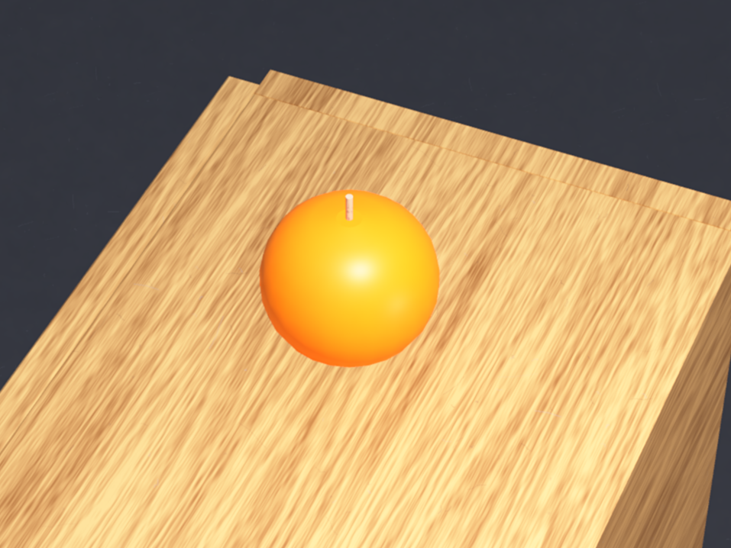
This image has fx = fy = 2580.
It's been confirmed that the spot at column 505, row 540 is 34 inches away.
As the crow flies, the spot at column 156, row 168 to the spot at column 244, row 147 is 69 inches.
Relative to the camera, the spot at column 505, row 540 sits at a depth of 34 inches.
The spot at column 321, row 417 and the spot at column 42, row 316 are 68 inches apart.
